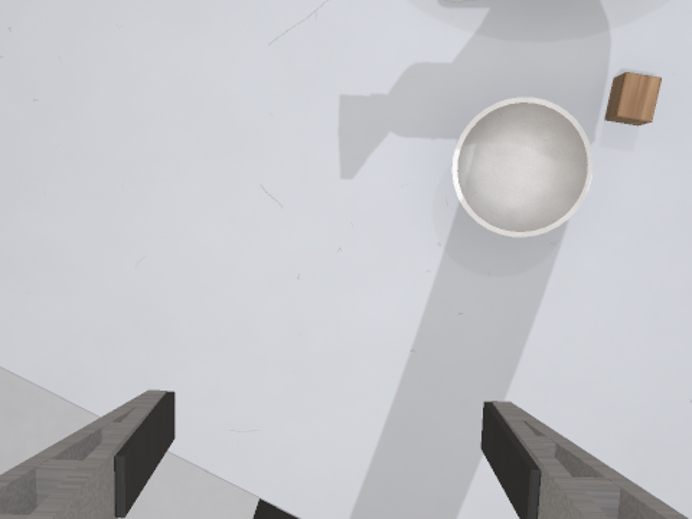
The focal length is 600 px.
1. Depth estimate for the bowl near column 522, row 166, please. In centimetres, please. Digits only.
37
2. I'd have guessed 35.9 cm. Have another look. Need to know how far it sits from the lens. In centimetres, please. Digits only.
37
